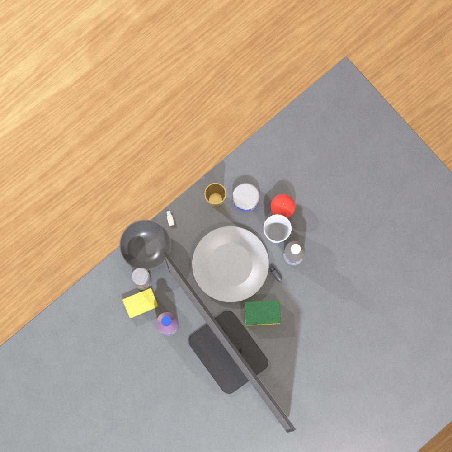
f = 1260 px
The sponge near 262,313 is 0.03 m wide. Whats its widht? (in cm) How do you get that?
True span ≈ 3.0 cm (as stated)
No estimate is needed, so the answer is 3.0 cm.
